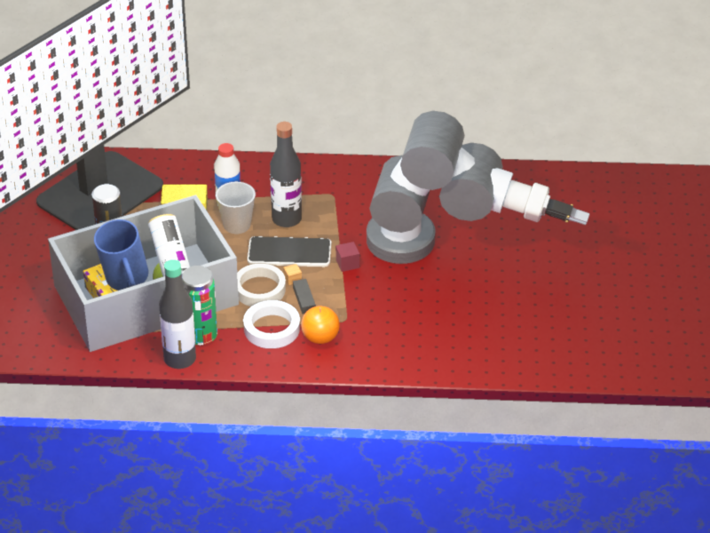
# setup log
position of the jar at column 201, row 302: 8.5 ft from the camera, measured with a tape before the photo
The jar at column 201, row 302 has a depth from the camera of 8.5 ft.
